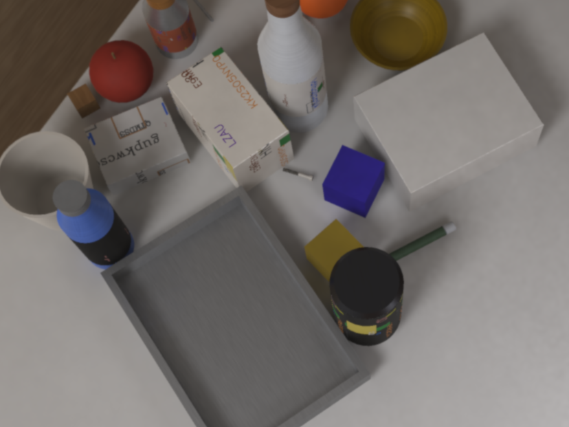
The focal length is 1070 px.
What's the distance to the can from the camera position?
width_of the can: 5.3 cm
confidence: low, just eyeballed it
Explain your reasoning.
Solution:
Actual size ≈ 6.2 cm
Opposite edges: (331, 296), (402, 296)
Size in the image = 402 - 331 = 71 px
Distance from the camera = focal length × actual size / size in the image = 1070 × 6.2 / 71 = 93.4 cm
